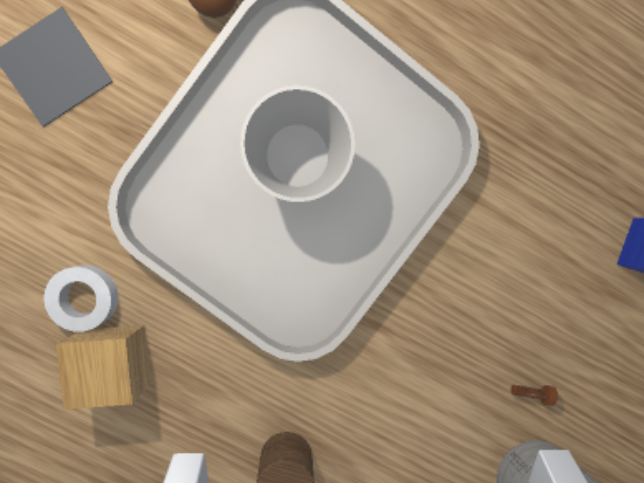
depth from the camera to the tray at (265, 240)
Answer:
47 cm or so.
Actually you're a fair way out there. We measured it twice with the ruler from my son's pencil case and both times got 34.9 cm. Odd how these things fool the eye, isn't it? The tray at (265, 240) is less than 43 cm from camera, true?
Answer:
Yes
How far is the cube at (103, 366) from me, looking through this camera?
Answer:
The camera is 30.9 cm from the cube at (103, 366).
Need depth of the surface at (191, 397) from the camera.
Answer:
It's 35.3 cm away.
